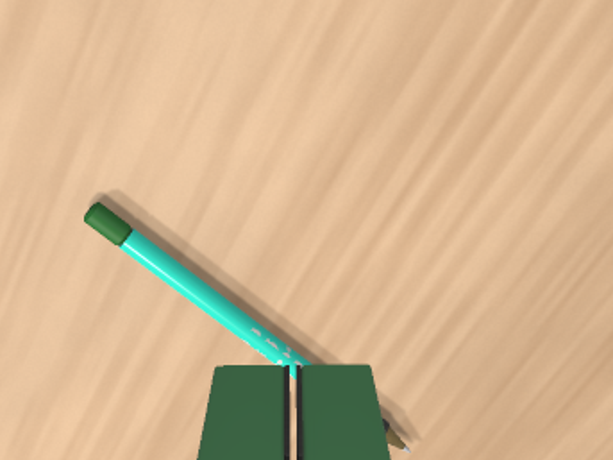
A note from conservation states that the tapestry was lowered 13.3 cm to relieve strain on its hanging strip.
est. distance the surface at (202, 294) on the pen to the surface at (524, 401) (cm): 10.8
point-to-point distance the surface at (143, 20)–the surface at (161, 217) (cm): 5.6
